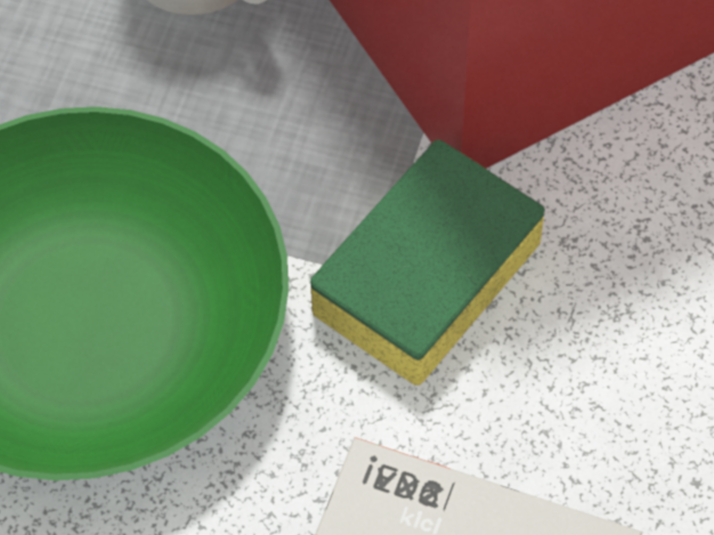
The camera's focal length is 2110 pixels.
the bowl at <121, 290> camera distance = 990mm
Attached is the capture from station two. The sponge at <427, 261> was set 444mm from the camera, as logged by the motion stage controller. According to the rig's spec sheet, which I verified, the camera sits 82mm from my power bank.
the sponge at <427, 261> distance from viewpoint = 444mm
